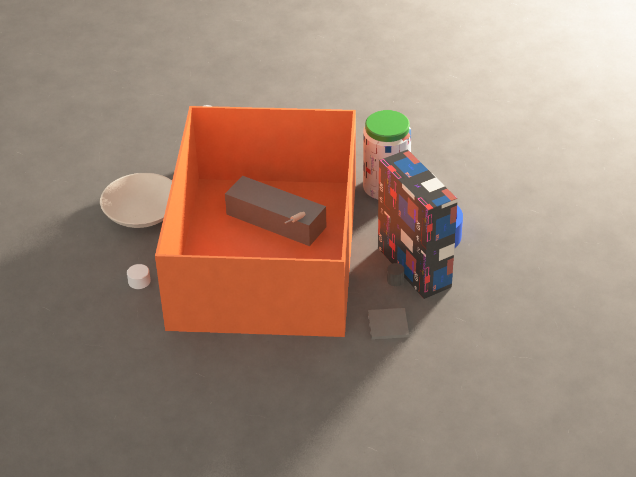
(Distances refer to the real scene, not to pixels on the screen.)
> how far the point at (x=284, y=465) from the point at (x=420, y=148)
Close to 0.81 m.
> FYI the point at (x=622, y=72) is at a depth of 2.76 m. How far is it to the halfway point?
That would be 1.38 m.
